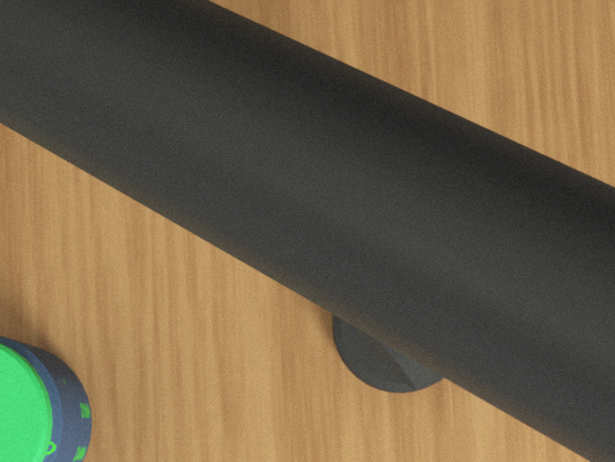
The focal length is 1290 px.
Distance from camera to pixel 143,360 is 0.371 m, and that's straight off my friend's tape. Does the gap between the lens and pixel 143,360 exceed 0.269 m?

Yes.

